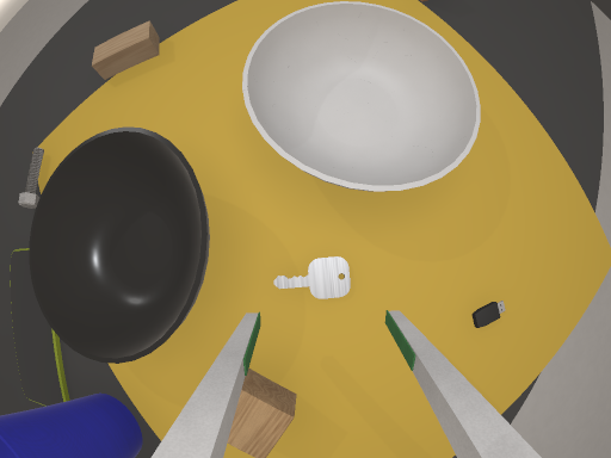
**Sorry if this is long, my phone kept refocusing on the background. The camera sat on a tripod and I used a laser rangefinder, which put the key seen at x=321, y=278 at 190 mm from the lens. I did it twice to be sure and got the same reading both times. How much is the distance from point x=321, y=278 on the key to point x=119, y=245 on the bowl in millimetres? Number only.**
153

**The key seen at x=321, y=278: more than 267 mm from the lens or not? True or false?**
false

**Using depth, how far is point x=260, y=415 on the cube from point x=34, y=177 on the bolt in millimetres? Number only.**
290

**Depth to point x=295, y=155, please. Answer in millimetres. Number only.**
178

